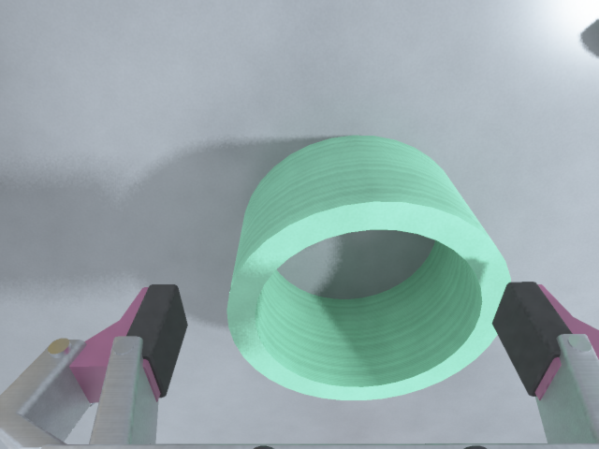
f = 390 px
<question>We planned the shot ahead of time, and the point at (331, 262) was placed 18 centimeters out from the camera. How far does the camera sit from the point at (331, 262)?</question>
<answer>18 centimeters</answer>
